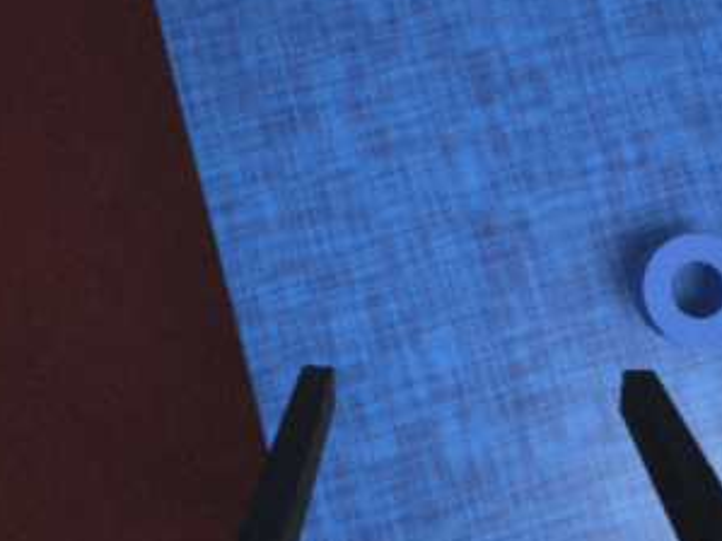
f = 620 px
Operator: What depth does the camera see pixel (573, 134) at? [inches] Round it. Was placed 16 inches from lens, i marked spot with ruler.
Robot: 16
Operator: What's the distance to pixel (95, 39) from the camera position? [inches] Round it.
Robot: 53
